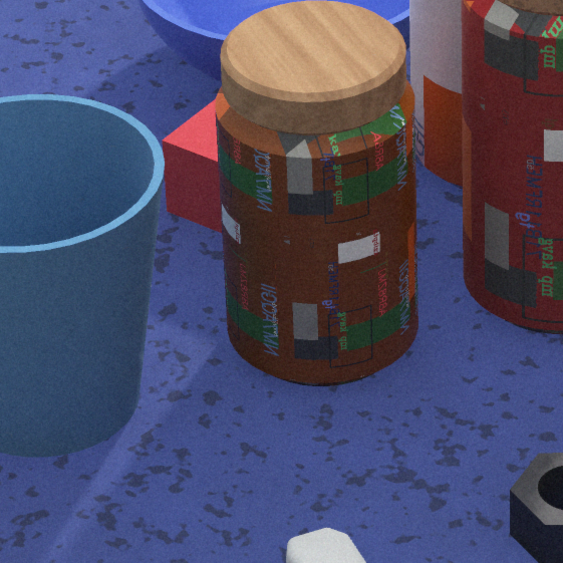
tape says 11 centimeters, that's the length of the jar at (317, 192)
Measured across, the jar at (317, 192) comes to 5.5 centimeters.
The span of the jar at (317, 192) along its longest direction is 11 centimeters.
